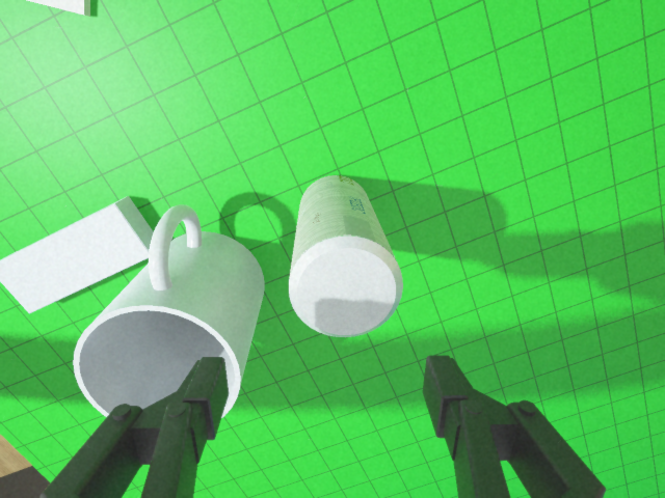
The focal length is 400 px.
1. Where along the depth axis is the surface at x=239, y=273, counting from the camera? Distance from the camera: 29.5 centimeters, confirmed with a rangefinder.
29.5 centimeters
